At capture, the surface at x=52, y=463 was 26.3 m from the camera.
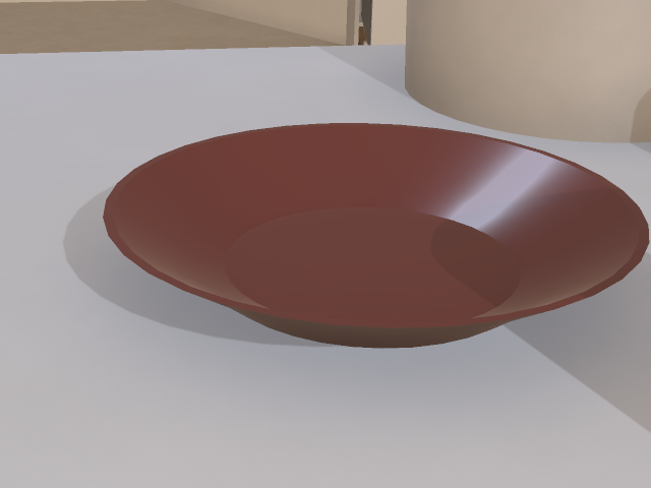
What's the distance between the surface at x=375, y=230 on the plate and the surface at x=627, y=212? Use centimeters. 8.3 cm
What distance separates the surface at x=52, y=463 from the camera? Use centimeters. About 26.3 cm, going by the photo. Is 26.3 m a typo?
